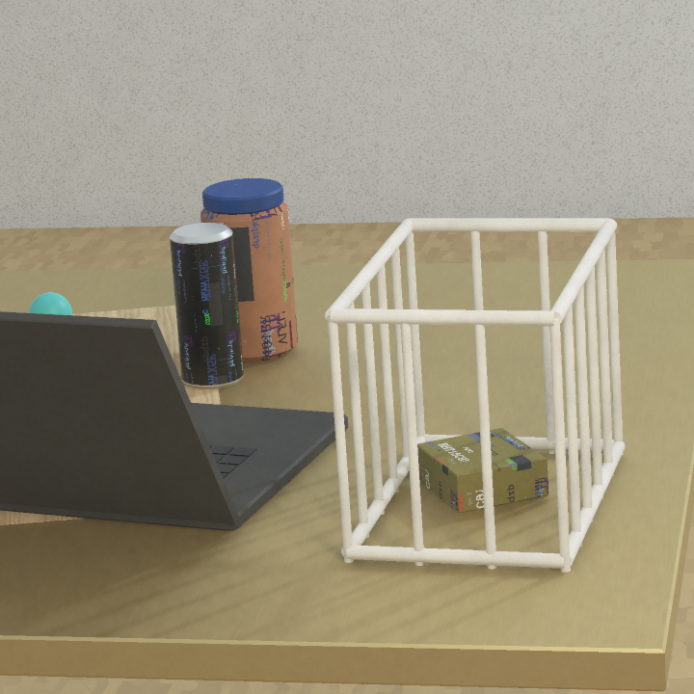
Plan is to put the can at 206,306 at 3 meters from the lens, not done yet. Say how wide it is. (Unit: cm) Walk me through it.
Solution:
Depth: about 230.6 cm
Endpoints: (175, 308), (237, 303)
Apparent span = sqrt((237 - 175)^2 + (308 - 303)^2) = 62 px
Focal length: about 2750 px
Physical span = depth * apparent span / focal length = 230.6 * 62 / 2750 = 5.2 cm
